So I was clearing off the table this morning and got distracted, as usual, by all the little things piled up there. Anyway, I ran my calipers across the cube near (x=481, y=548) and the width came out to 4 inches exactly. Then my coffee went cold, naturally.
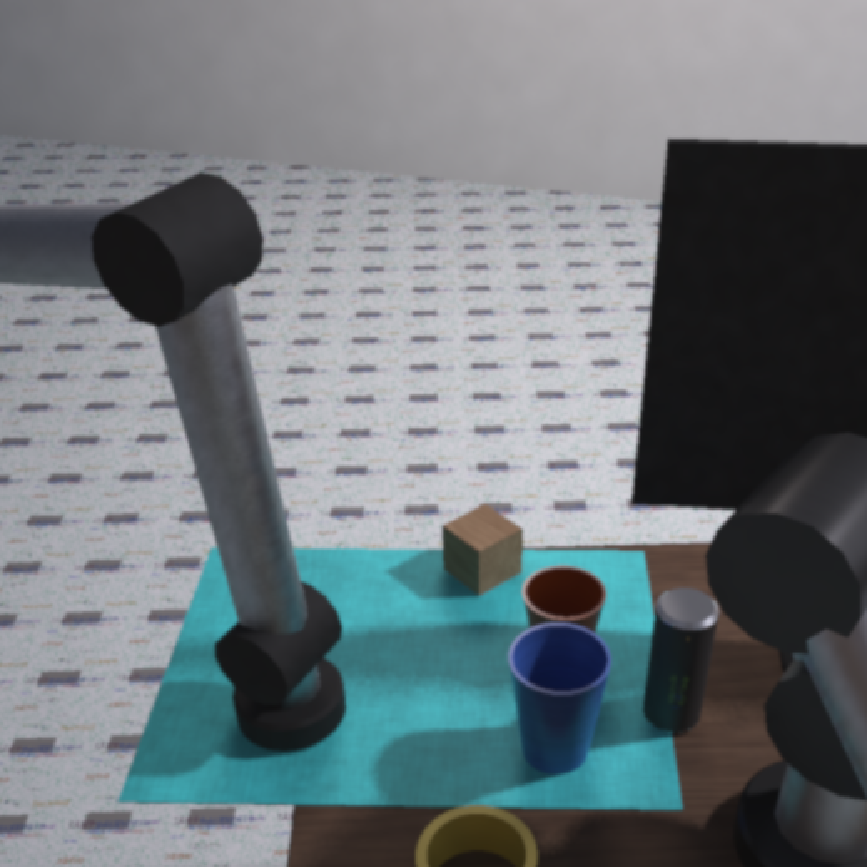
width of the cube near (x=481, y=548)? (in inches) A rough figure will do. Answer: 4 inches
